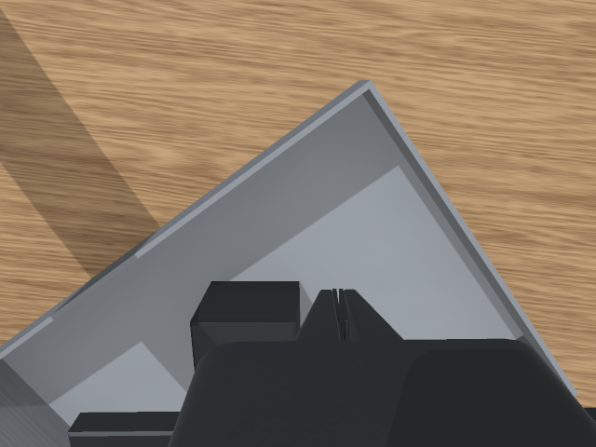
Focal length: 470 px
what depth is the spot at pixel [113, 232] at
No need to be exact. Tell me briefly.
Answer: Approximately 11 inches.
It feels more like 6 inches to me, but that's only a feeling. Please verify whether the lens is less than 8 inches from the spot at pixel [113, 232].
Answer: nope
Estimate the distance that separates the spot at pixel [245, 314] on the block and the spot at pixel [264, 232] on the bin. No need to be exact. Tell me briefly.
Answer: Just about 2 inches.
